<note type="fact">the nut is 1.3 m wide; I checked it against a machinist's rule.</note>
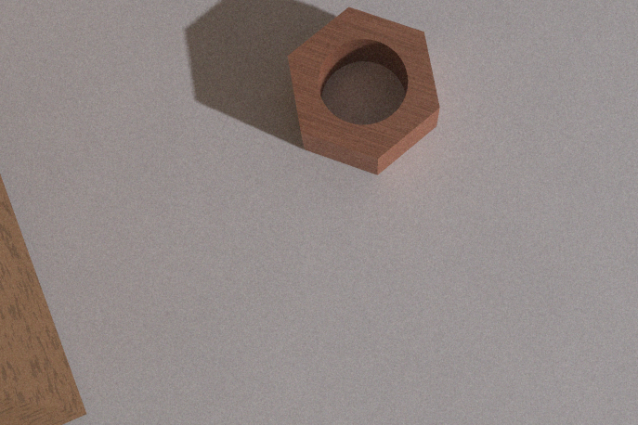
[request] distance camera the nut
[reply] 11.9 inches or so.
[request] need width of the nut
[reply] I think there's been a mix-up: it looks like 1.3 inches, not 1.3 m.
